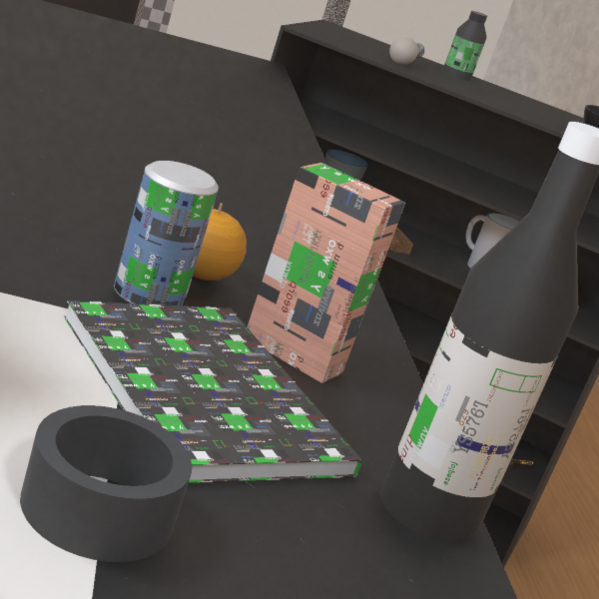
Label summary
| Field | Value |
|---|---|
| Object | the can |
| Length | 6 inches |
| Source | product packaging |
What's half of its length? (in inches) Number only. 3
